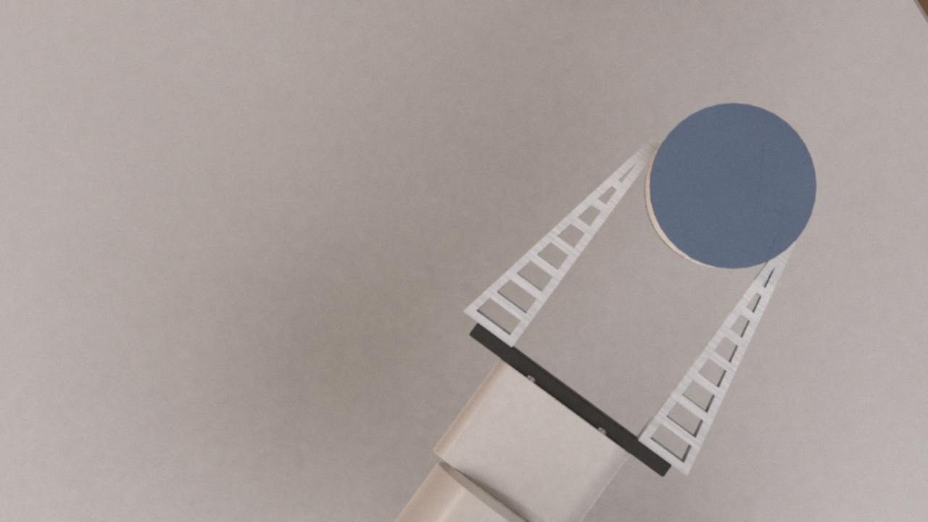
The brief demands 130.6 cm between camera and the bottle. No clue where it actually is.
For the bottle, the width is 6.2 cm.
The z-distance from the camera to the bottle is 111.9 cm.
